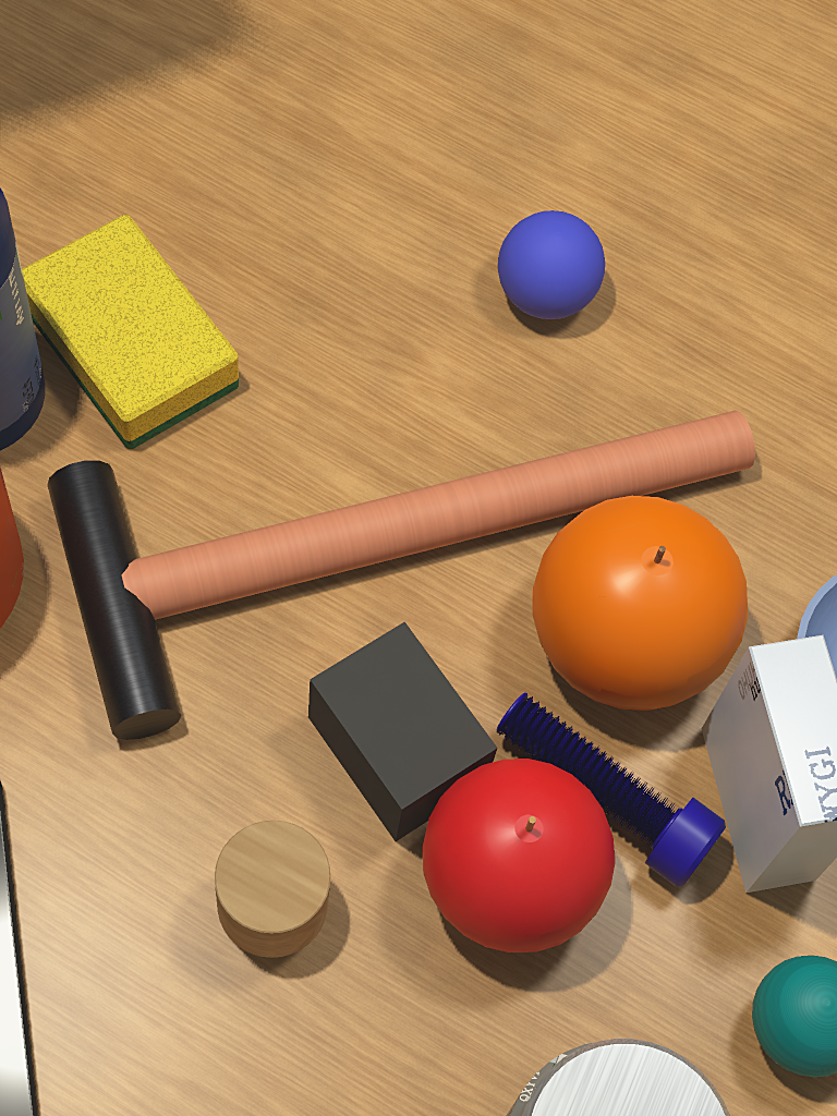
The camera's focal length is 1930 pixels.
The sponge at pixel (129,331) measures 6 centimeters across.
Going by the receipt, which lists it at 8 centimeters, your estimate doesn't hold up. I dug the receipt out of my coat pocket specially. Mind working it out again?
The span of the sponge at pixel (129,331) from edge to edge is 8 centimeters.
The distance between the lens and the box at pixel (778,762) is 91 centimeters.
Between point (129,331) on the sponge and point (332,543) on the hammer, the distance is 17 centimeters.
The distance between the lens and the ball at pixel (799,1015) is 92 centimeters.
